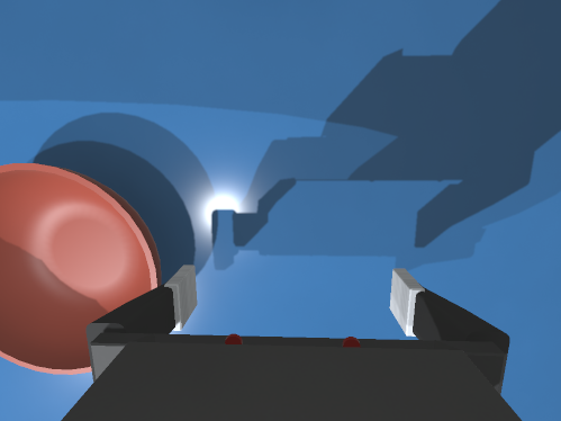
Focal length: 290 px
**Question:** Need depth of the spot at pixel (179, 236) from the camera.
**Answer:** 6.7 inches

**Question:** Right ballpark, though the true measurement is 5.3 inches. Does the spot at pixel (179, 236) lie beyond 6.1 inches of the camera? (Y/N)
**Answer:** N

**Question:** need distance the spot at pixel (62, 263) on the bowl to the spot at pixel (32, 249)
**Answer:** 0.6 inches

